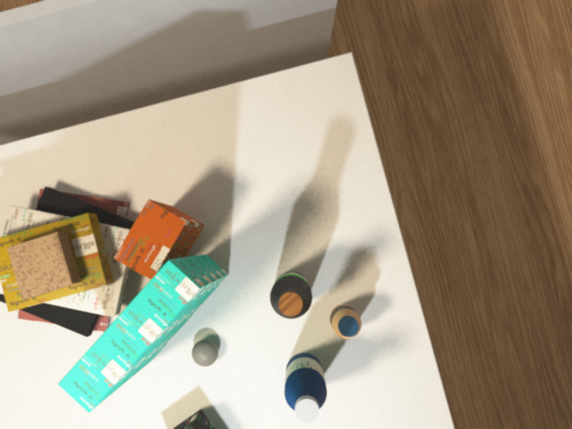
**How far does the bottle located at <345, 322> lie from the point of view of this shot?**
88.3 cm

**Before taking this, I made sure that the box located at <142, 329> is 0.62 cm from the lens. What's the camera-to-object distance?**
Roughly 69.1 cm. The 0.62 cm figure must have the wrong number or unit.

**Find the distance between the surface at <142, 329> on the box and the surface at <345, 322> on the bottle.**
31.8 cm

